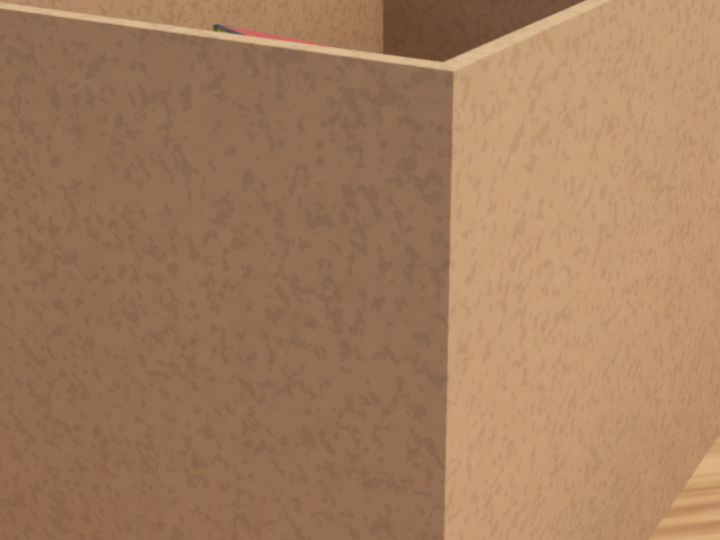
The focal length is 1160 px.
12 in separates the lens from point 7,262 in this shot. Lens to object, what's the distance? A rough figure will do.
12 in.

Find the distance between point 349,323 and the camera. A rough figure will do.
10 in.

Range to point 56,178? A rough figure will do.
11 in.

